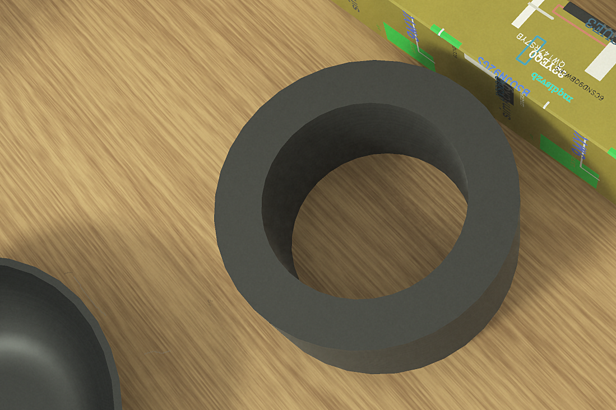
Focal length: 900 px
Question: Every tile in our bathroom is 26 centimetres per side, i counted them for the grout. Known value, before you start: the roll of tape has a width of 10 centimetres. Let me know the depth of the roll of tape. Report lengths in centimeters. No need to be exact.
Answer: 32 centimetres

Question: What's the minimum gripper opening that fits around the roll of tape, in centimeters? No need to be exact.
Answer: 10 centimetres

